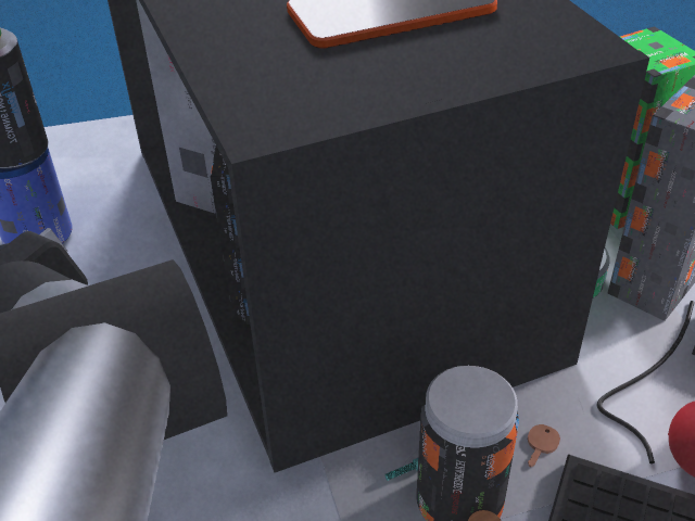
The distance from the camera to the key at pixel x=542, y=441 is 0.73 m.
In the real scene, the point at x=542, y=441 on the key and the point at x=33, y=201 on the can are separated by 0.55 m, point to point.
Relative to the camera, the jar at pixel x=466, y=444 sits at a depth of 0.59 m.
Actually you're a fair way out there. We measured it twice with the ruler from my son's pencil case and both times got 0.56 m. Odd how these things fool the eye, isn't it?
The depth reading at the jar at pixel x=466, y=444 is 0.56 m.
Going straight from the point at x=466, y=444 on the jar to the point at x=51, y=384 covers 0.3 m.
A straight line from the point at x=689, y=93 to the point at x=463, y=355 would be 0.28 m long.
